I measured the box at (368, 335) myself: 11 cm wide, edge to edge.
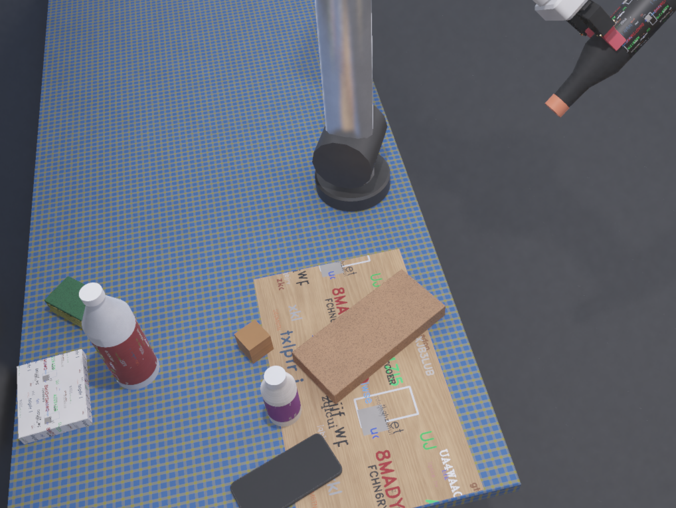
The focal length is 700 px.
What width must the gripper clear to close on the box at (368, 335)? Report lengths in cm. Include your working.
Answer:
Actual span = 11.0 cm, as given
No estimate is needed, so the answer is 11.0 cm.
